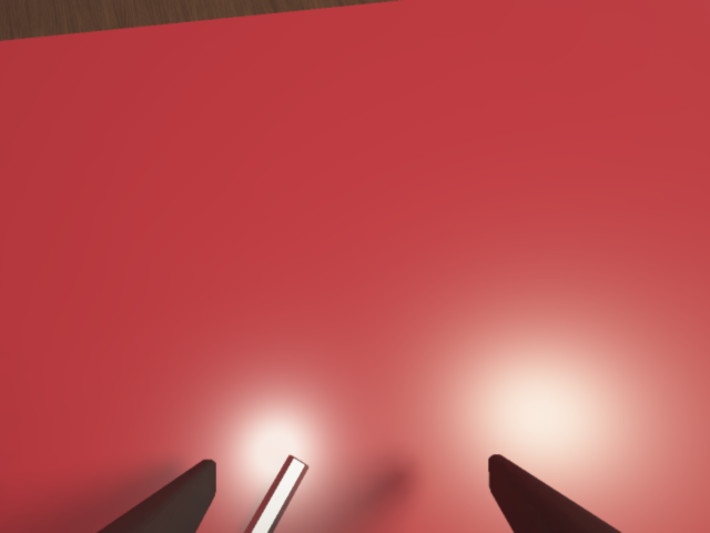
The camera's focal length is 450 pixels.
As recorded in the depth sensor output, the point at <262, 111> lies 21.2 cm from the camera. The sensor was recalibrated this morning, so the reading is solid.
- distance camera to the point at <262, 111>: 21.2 cm
